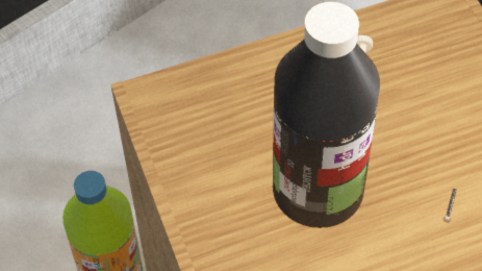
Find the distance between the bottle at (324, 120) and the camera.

61.4 cm

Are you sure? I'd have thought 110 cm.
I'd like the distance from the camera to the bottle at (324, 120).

61.4 cm

